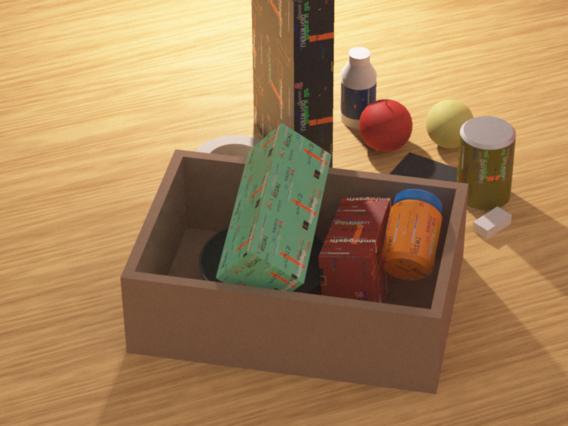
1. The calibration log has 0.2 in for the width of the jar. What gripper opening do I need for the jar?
Roughly 0.2 feet. The 0.2 in figure must have the wrong number or unit.
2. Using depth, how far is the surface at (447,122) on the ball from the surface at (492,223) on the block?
Somewhere around 0.6 feet.
